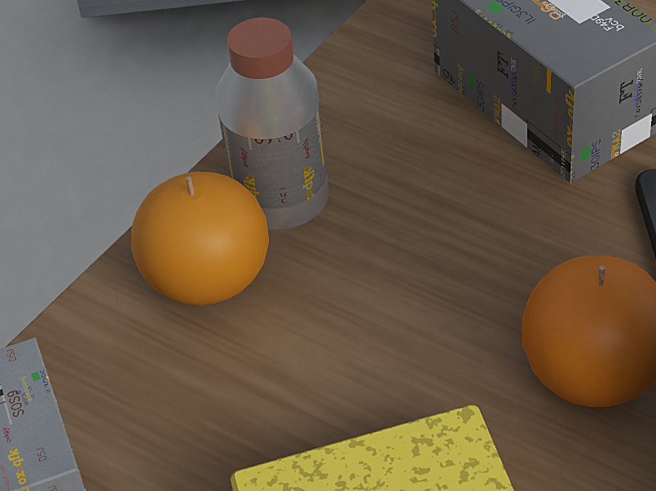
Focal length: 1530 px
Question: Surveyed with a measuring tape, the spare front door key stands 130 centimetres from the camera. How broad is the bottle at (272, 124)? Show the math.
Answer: Depth ≈ 74.0 cm
Edges: (222, 131), (321, 115)
Size in pixels = √((321 − 222)² + (131 − 115)²) = 100 px
Actual size = depth × size in pixels / focal length = 74.0 × 100 / 1530 = 4.8 cm
